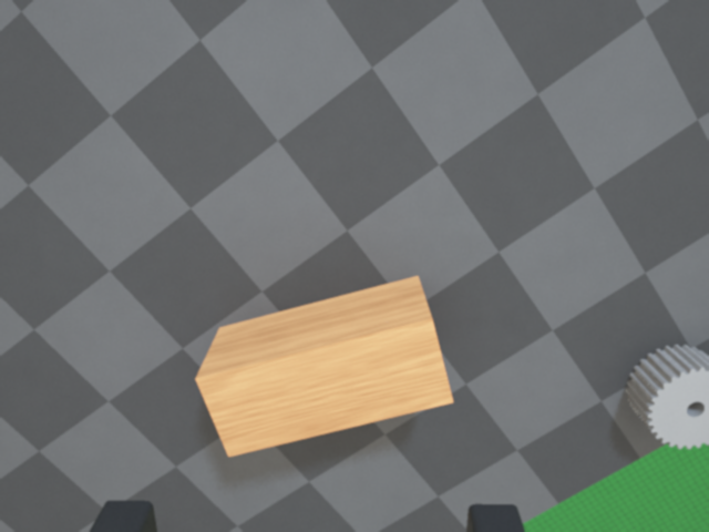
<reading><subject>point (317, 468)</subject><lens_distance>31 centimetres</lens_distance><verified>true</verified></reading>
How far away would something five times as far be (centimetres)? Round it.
Going by the figure you gave, it's 155 centimetres.
